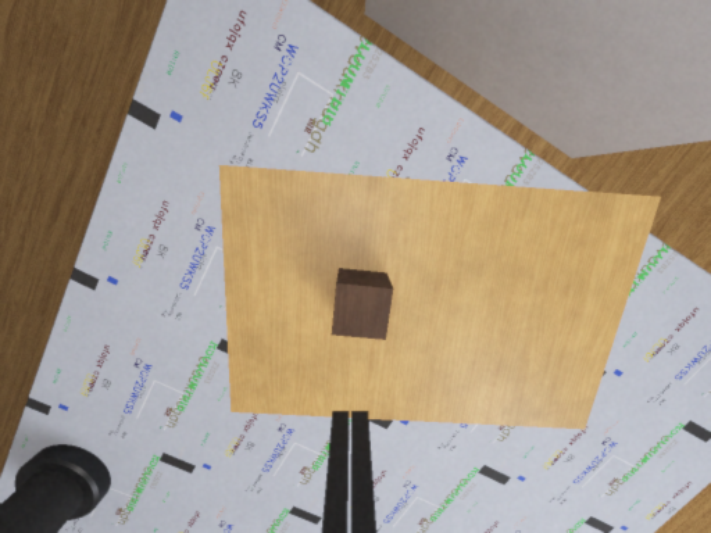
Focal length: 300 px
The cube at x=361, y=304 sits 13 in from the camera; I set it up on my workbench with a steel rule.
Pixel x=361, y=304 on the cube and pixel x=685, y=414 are 21 in apart.
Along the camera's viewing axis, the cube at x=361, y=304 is 13 in out.
